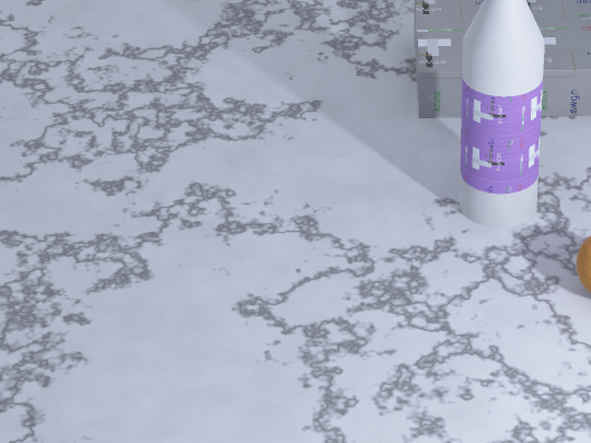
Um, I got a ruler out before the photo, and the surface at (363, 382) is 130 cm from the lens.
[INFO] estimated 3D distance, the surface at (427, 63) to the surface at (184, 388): 42 cm
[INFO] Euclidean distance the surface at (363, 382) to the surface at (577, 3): 52 cm
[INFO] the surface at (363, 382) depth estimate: 130 cm
